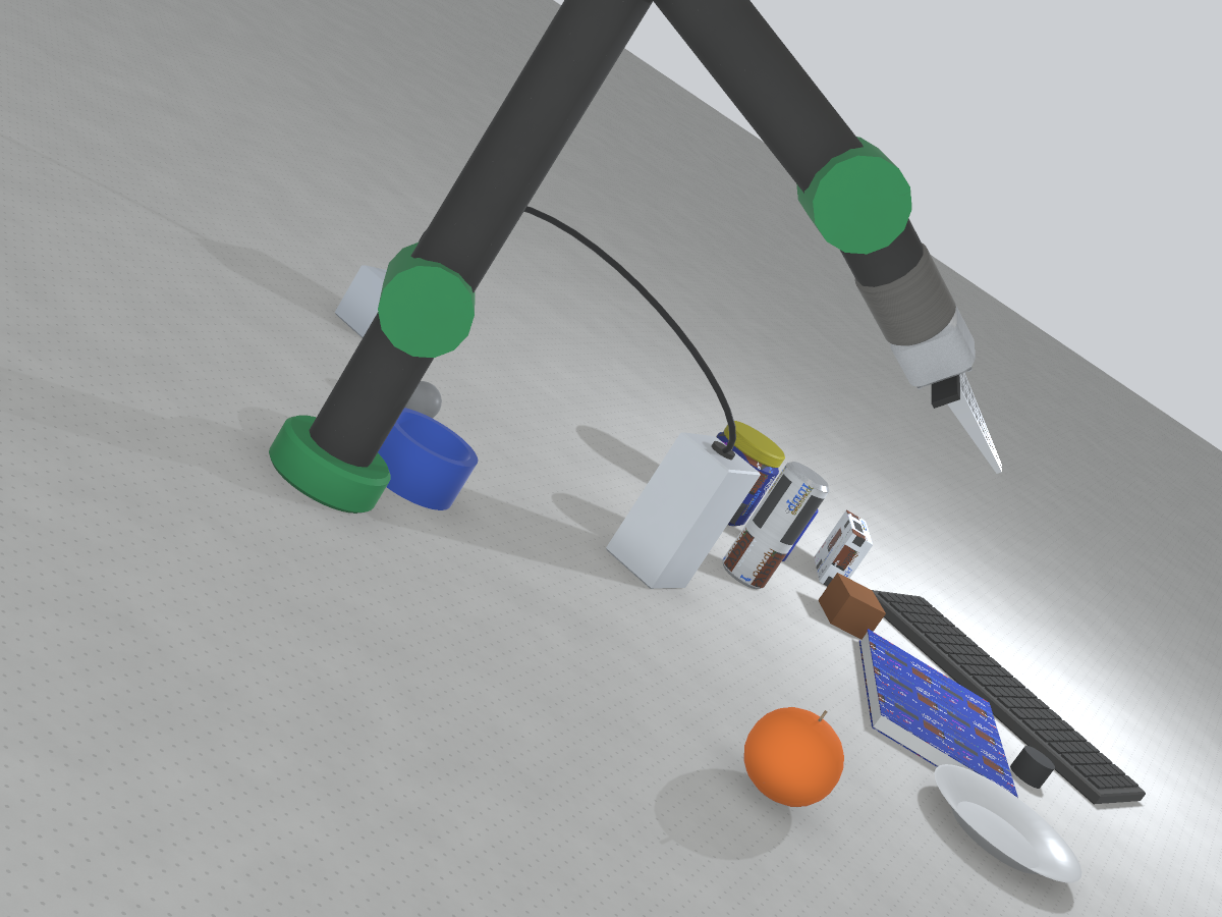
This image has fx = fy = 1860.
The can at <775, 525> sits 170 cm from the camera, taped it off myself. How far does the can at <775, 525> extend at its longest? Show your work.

Distance from the camera ≈ 170.0 cm (from the question)
Edge pixels: (738, 581), (812, 471)
Apparent size = sqrt((812 - 738)^2 + (581 - 471)^2) = 133 px
Real size = distance from the camera * apparent size / focal length = 170.0 * 133 / 1860 = 12.2 cm
